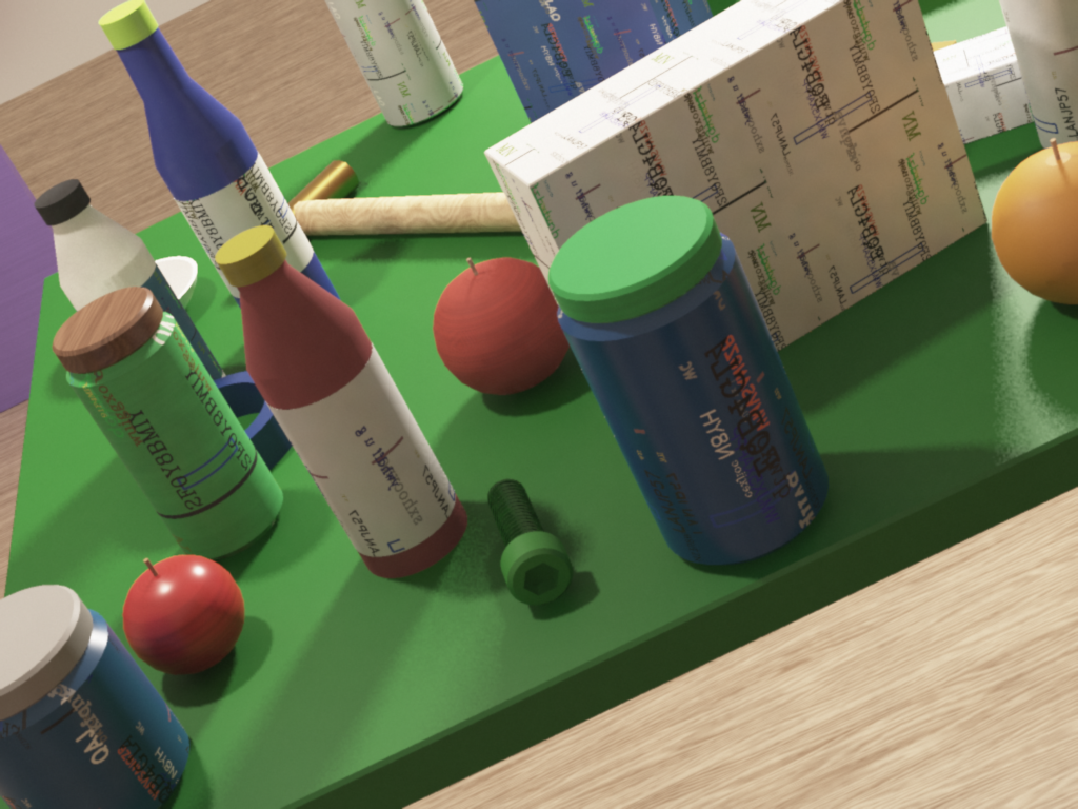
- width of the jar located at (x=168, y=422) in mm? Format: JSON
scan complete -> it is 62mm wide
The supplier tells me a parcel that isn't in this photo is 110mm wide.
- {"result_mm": 62}
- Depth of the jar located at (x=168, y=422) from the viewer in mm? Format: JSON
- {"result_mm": 909}
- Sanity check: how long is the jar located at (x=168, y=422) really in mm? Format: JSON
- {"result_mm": 155}
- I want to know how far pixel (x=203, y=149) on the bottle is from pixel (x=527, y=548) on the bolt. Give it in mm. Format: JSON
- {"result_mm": 403}
